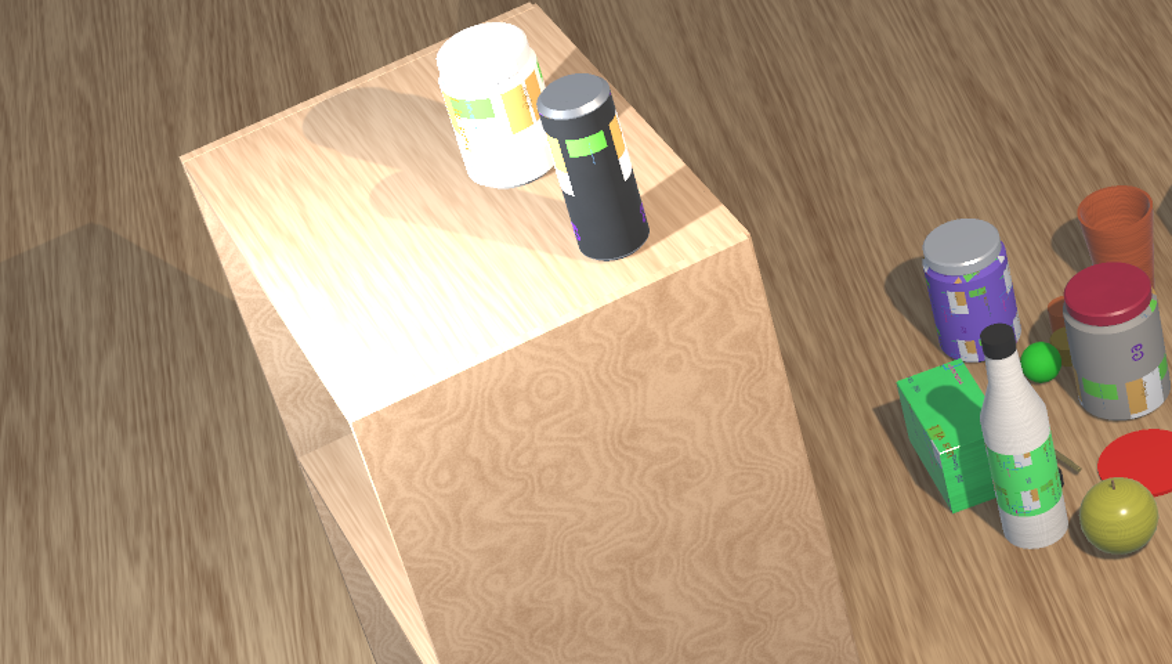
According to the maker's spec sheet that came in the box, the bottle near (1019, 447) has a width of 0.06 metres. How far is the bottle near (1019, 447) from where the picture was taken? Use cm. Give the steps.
Real size: about 6.0 cm (as stated)
Edge pixels: (984, 442), (1049, 429)
Size in pixels = sqrt((1049 - 984)^2 + (442 - 429)^2) = 66 px
Focal length: about 3110 px
Depth = focal length * real size / size in pixels = 3110 * 6.0 / 66 = 282.7 cm
